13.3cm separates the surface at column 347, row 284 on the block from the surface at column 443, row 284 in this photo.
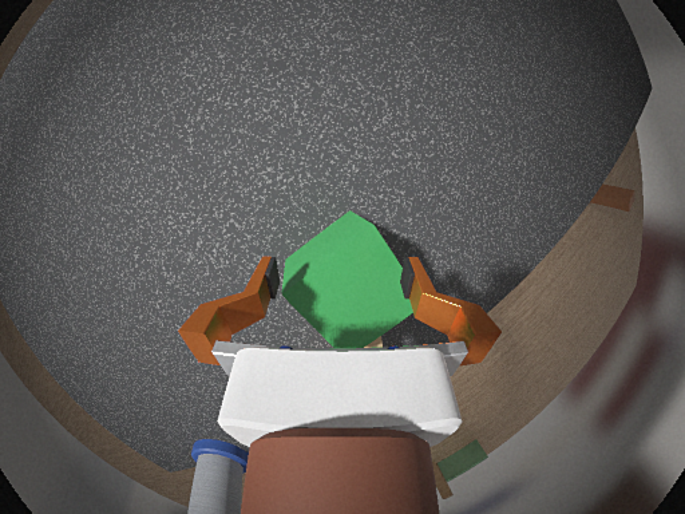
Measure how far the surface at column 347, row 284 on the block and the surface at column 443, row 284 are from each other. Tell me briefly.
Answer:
It comes to 13.3cm.
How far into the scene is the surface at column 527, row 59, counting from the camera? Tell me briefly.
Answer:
17.2cm from the camera.
